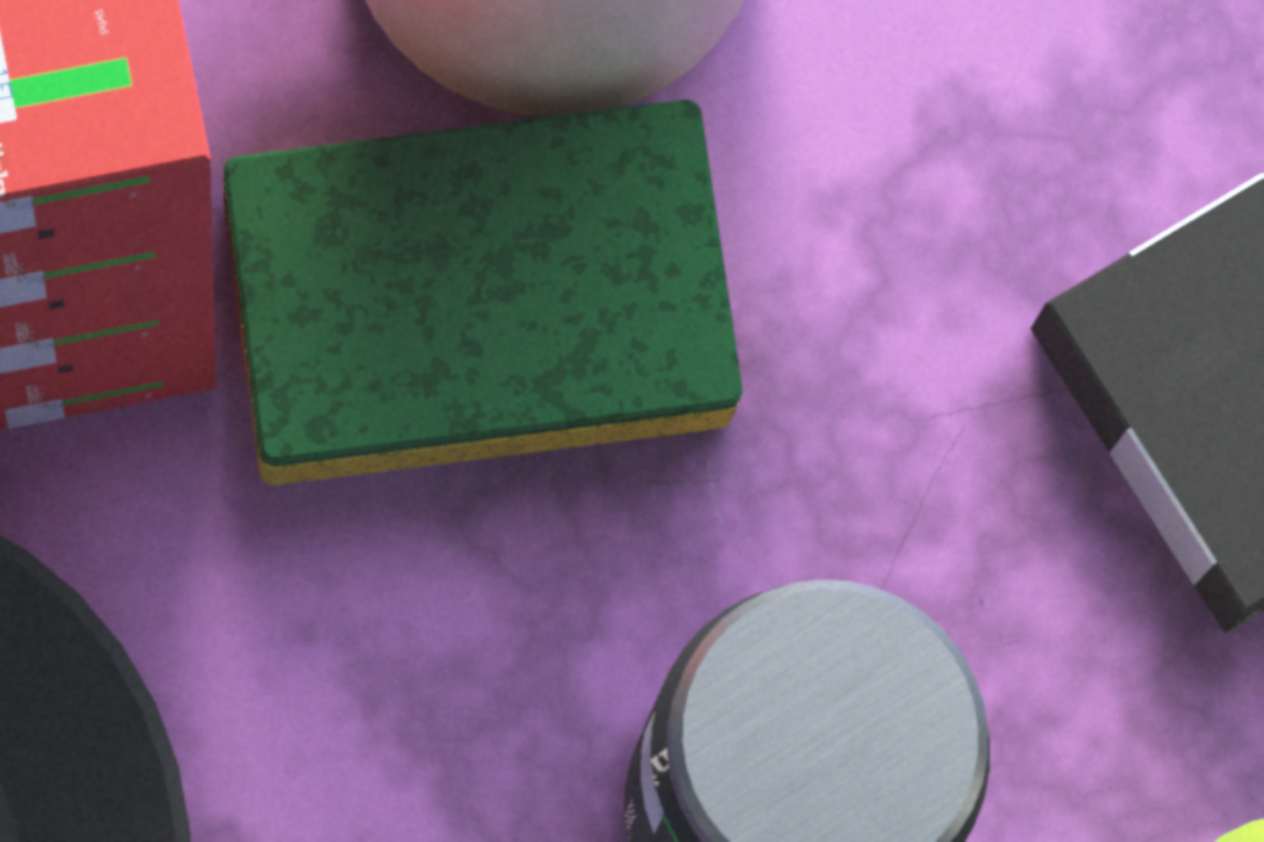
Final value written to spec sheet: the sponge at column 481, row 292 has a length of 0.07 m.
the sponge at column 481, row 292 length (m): 0.07
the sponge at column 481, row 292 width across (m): 0.05
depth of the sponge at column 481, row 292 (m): 0.92
